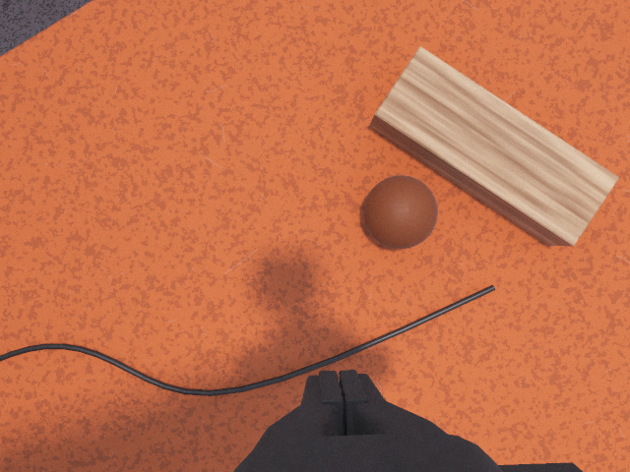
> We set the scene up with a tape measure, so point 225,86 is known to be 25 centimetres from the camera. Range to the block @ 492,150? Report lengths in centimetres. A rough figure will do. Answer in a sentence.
The block @ 492,150 sits 22 centimetres from the camera.
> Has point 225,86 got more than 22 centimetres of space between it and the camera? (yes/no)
Yes
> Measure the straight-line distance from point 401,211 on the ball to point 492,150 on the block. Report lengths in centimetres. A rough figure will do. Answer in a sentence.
Taking depth into account, point 401,211 on the ball and point 492,150 on the block are 5 centimetres apart.
